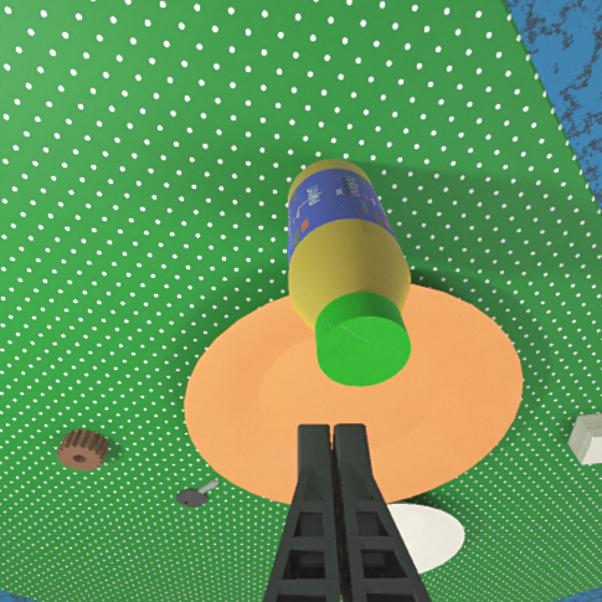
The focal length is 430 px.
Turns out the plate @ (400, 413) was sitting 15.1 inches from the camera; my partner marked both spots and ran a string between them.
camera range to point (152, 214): 10.7 inches
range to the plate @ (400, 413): 15.1 inches
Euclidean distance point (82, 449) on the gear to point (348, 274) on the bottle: 13 inches
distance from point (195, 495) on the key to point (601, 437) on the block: 15.6 inches
